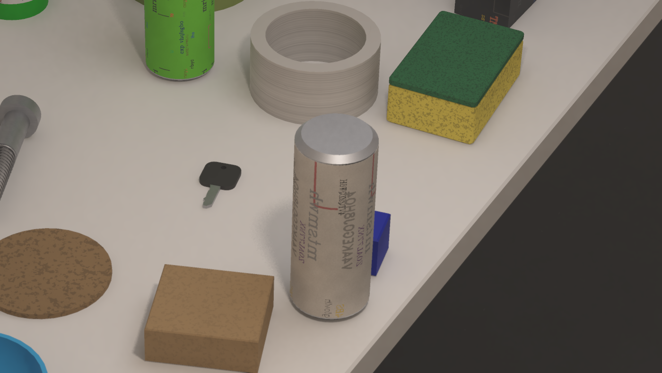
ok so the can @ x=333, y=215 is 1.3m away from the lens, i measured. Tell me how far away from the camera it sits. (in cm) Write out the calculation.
Depth = 130.0 cm (given)
So the depth is 130.0 cm.
